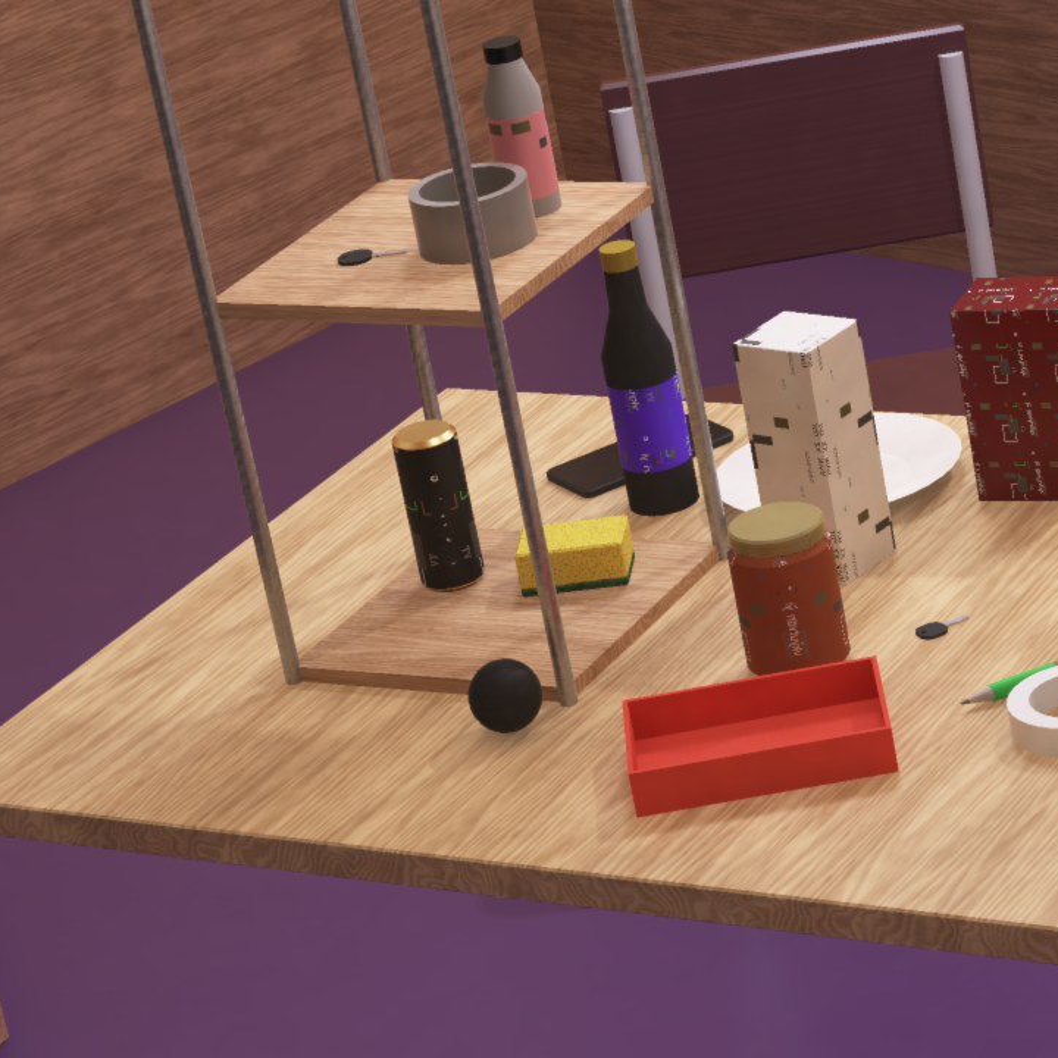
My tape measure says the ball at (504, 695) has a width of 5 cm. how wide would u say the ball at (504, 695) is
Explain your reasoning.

True size: about 5.0 cm (from the question)
No estimate is needed, so the answer is 5.0 cm.
